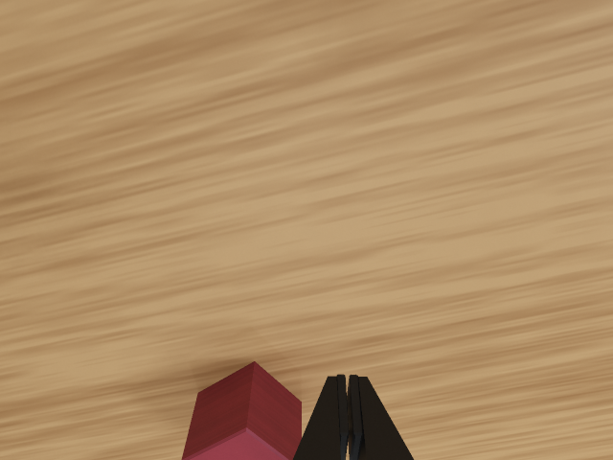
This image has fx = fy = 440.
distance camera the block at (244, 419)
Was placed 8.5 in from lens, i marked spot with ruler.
8.5 in
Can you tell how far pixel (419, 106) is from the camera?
~6.9 in
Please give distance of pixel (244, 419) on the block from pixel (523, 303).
~6 in
